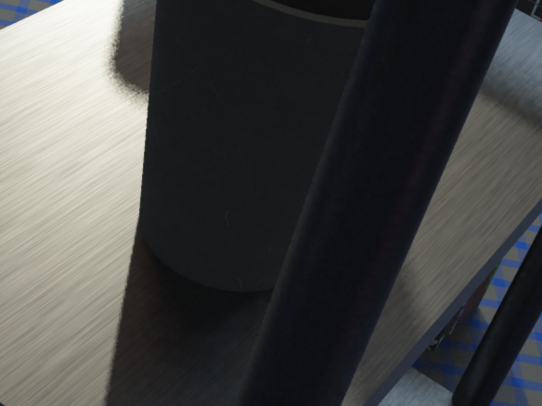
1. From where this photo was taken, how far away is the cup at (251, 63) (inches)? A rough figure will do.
11
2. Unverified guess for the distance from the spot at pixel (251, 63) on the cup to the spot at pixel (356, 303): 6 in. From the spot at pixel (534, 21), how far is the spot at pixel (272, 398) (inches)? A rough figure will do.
13
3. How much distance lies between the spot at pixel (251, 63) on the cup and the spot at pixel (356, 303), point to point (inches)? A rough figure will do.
4
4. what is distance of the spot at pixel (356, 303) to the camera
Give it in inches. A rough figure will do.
8
